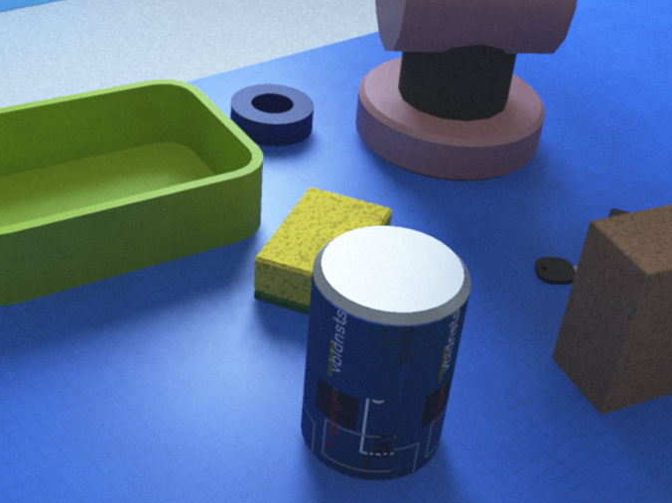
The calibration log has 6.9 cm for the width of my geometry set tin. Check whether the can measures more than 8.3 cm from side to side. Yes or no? No.
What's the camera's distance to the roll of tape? 78.9 cm.
